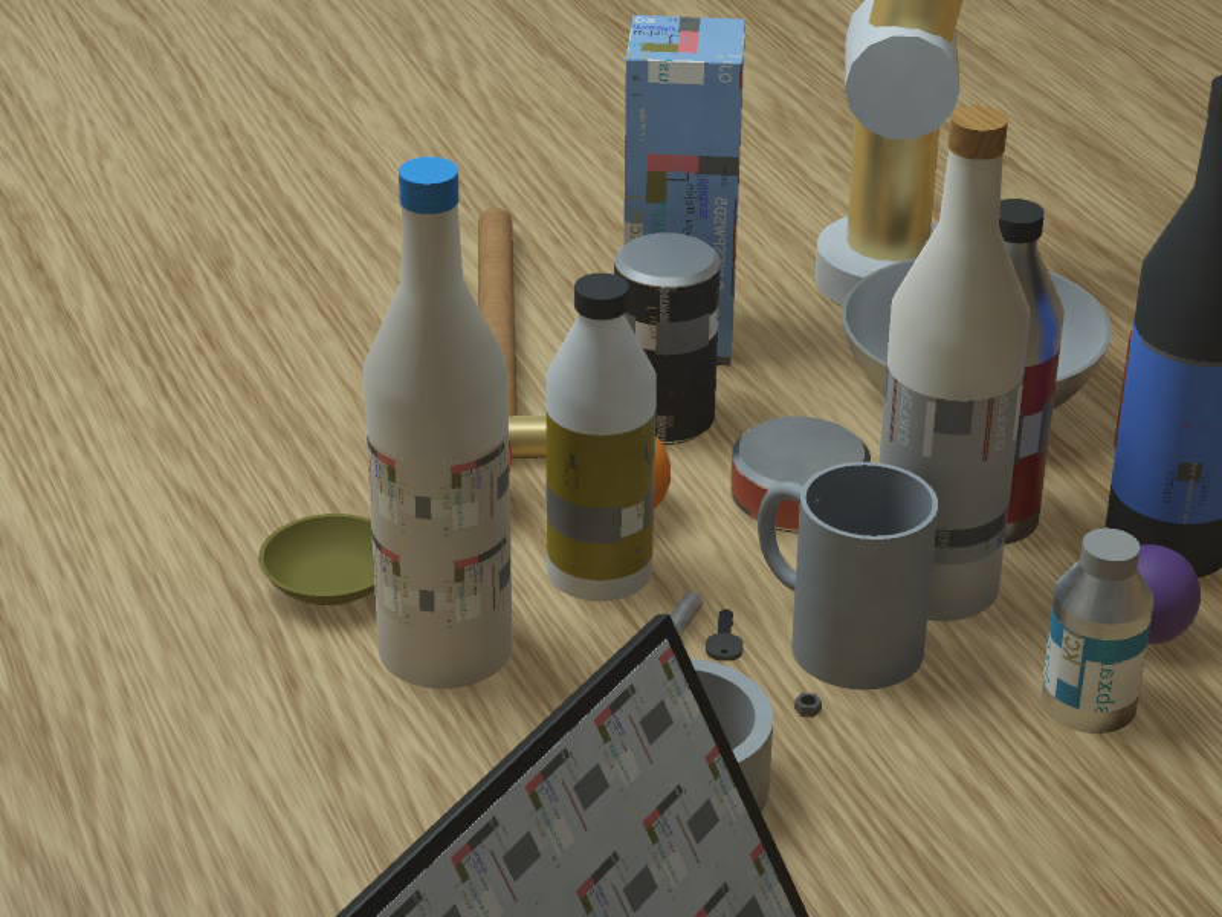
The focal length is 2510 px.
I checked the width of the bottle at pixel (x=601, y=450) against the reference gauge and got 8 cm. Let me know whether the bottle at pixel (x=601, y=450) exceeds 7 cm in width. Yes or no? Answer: Yes
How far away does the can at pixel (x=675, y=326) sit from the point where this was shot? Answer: About 202 cm
